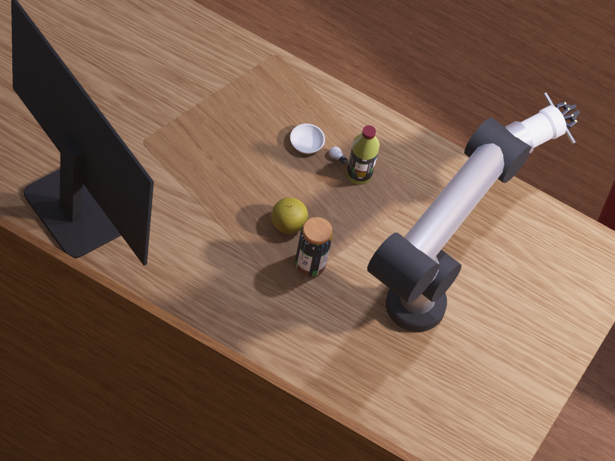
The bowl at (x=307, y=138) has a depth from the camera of 5.1 m.
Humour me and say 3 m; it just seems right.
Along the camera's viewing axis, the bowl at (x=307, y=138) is 5.1 m out.
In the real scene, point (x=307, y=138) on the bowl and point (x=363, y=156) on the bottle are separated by 0.2 m, point to point.
